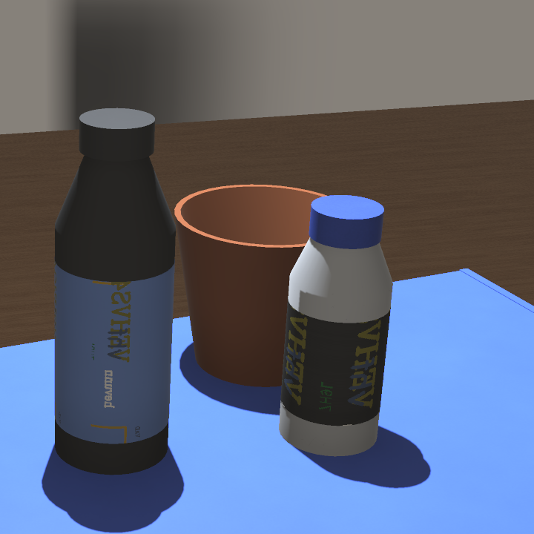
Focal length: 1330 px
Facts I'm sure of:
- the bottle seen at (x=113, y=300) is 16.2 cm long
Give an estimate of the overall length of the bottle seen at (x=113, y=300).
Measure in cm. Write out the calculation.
True span ≈ 16.2 cm (given)
Answer: 16.2 cm
